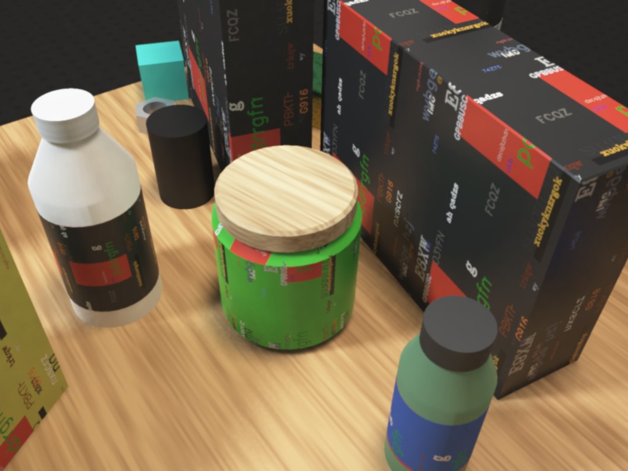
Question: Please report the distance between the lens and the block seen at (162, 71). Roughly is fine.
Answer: 56 centimeters

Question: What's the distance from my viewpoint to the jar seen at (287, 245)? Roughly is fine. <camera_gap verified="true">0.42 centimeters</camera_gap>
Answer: Roughly 32 centimeters. The 0.42 centimeters figure must have the wrong number or unit.

